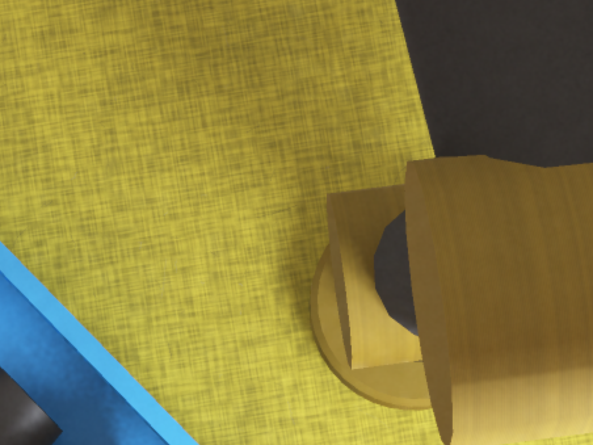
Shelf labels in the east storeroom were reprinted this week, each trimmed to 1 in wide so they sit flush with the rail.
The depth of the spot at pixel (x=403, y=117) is 51 in.
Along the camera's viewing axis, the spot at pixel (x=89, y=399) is 49 in out.
